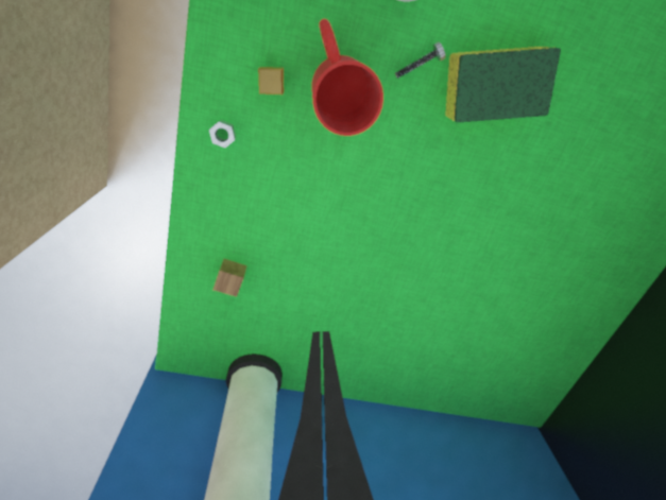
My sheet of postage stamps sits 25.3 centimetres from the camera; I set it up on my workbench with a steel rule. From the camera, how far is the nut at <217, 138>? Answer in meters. ~0.461 m.
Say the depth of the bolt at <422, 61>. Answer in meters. ~0.432 m.
